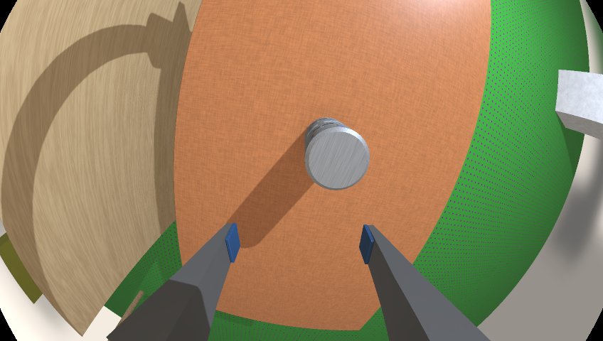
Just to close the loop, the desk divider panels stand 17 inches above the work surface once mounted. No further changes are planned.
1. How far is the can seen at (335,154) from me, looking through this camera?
7.7 inches
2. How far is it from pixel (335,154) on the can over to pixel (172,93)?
26.7 inches
